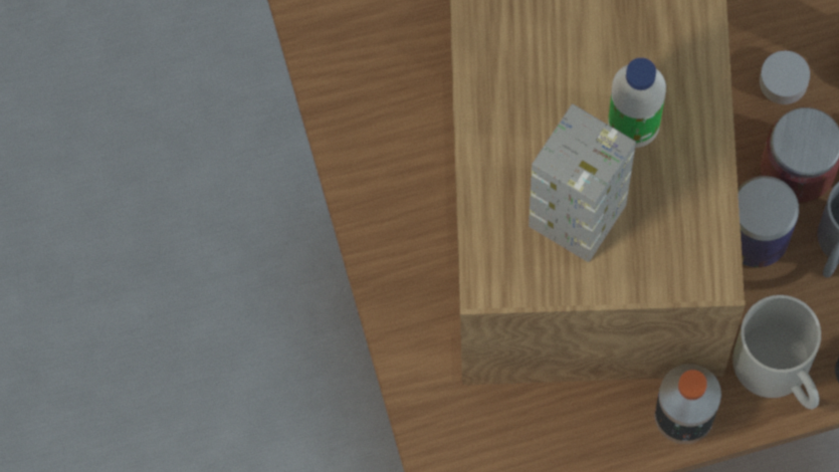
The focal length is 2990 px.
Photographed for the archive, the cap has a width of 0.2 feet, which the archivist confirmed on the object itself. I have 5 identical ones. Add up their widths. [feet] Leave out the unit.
1

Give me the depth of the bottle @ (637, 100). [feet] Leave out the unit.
10.6

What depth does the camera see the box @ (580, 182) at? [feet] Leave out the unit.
10.2

